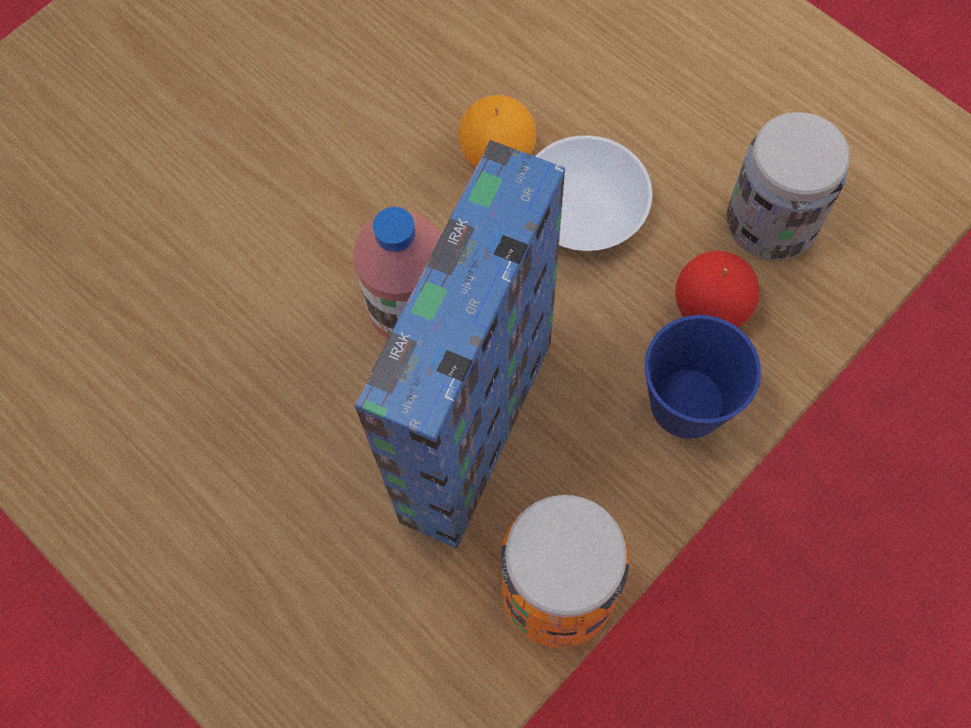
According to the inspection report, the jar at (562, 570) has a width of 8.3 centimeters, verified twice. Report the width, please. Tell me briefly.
8.3 centimeters wide.
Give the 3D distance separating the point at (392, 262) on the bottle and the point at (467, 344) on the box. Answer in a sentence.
I get 21.6 centimeters.
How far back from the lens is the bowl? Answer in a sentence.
The depth is 99.1 centimeters.
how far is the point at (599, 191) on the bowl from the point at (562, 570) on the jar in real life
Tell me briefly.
Straight line: 37.9 centimeters.
